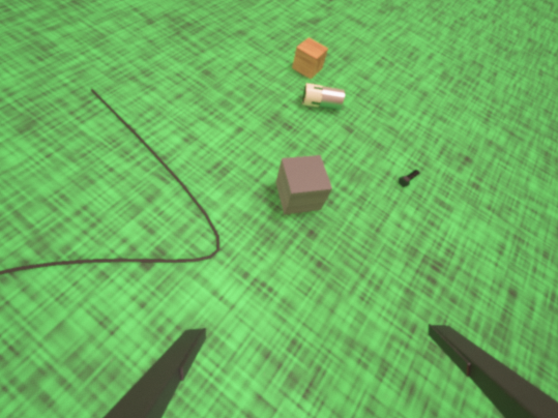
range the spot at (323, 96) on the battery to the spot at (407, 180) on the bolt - 148 mm
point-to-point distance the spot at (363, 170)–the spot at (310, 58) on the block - 173 mm
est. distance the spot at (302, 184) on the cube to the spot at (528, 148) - 374 mm
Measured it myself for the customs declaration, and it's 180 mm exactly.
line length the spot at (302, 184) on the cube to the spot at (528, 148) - 180 mm
